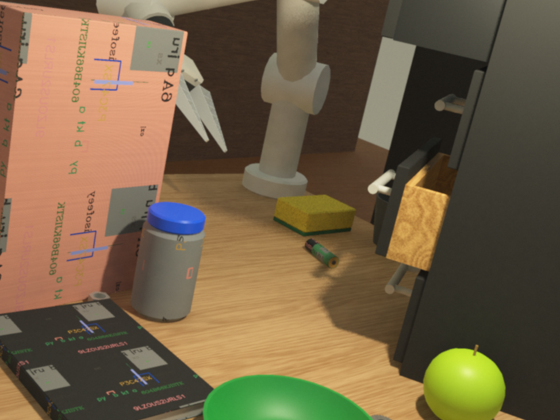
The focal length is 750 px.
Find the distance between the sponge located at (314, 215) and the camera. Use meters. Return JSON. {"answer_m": 1.135}
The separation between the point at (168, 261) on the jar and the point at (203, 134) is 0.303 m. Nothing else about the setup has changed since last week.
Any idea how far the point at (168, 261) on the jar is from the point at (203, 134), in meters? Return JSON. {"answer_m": 0.303}
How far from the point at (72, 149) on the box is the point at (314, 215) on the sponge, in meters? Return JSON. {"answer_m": 0.497}
